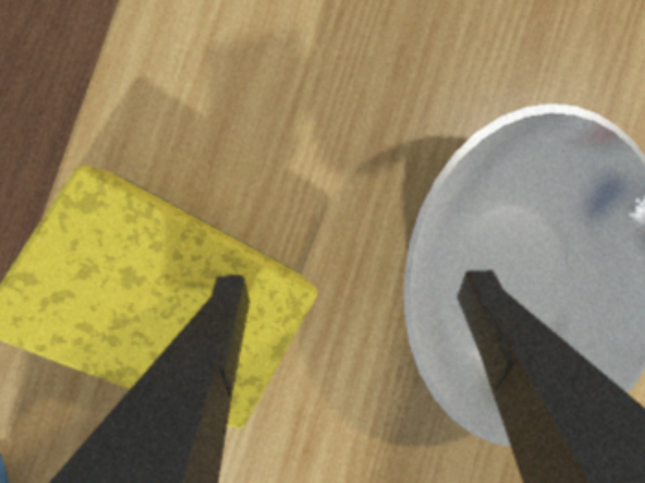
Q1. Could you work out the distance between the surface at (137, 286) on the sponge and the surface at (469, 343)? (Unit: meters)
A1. 0.162 metres

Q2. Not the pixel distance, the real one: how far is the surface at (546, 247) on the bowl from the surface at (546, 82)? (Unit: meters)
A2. 0.094 metres

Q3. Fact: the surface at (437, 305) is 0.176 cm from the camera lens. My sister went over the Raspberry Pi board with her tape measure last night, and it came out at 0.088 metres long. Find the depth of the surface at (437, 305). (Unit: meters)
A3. Roughly 0.176 metres. The 0.176 cm figure must have the wrong number or unit.

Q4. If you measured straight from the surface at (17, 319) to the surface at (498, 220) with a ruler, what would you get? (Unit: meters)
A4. 0.207 metres

